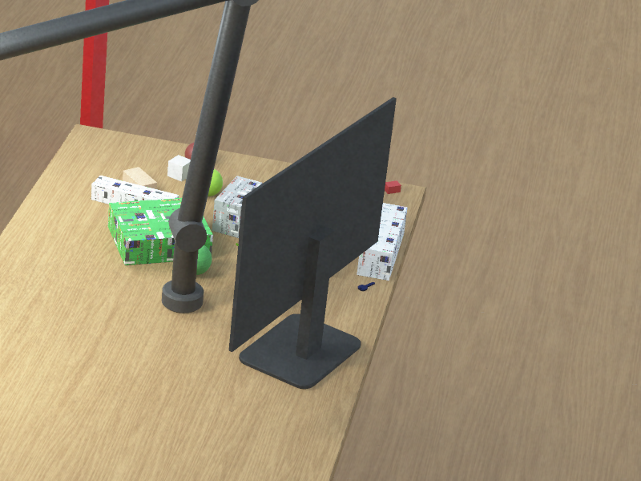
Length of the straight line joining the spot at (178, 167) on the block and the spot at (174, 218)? Approximately 0.53 m.
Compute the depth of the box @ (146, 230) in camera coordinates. 4.37 m.
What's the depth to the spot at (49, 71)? Roughly 6.86 m from the viewpoint.
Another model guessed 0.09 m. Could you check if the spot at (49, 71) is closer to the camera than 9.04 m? yes
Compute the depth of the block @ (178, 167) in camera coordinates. The depth is 4.68 m.
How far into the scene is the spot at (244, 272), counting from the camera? Around 3.8 m.
